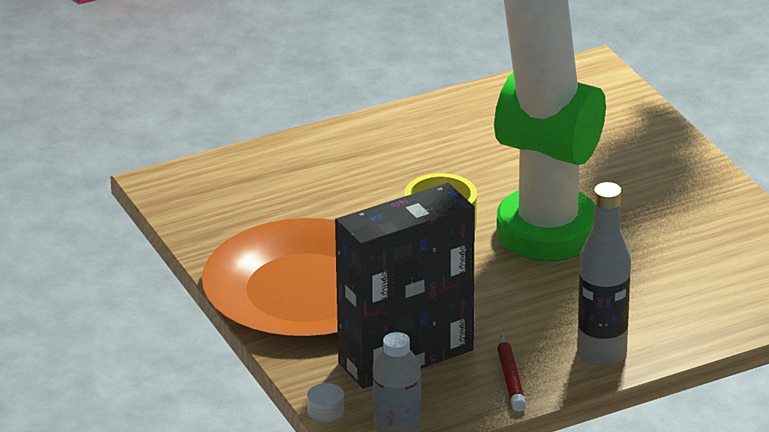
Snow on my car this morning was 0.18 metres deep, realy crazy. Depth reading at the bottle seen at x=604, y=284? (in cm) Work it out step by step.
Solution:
Real span ~ 5.9 cm
Opposite edges: (579, 273), (629, 275)
Apparent span = sqrt((629 - 579)**2 + (275 - 273)**2) = 50 px
Focal length ~ 3160 px
Distance from the camera = focal length * real span / apparent span = 3160 * 5.9 / 50 = 372.9 cm
